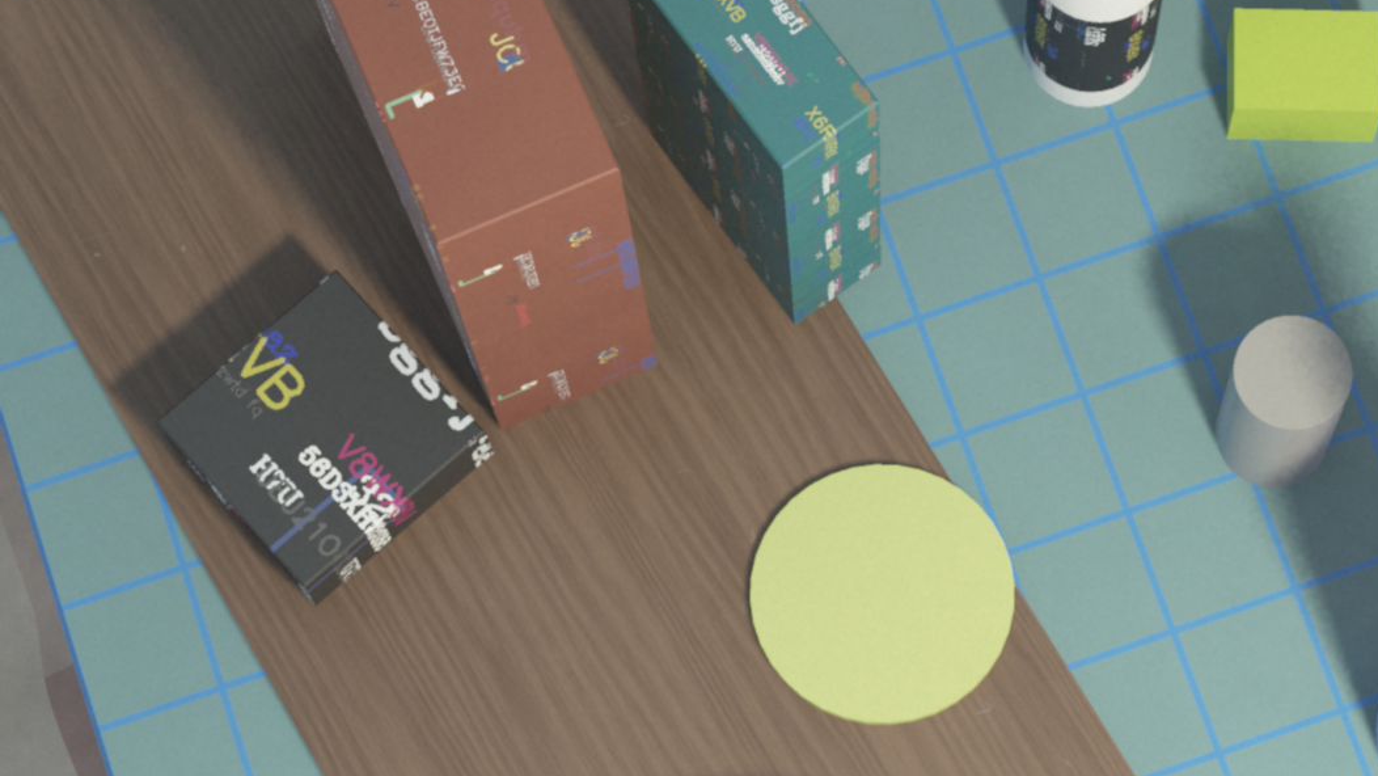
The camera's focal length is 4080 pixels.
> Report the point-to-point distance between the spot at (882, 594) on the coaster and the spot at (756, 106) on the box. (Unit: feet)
0.7 ft
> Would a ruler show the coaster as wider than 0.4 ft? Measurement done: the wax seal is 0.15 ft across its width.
no
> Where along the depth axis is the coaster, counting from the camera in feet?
4.5 ft
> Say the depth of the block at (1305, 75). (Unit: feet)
4.6 ft
